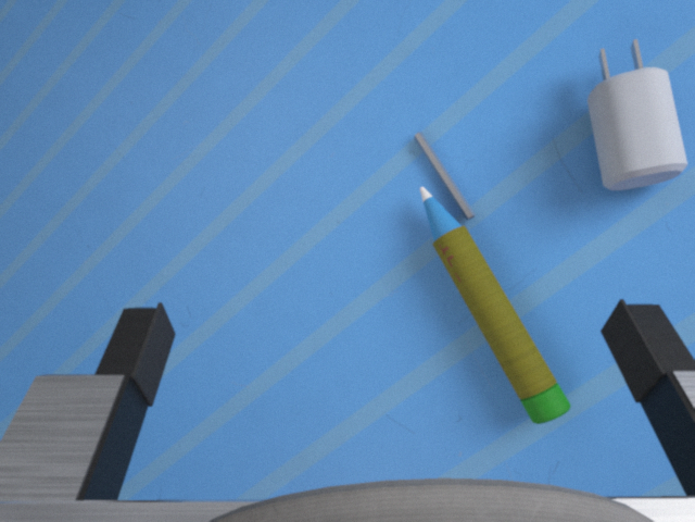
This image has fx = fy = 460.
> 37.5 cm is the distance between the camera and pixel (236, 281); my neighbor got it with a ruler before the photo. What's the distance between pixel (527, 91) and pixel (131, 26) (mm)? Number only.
372
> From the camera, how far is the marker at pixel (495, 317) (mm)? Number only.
276
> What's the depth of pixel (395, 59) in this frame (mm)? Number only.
340
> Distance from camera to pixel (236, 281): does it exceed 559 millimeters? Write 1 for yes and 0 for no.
0
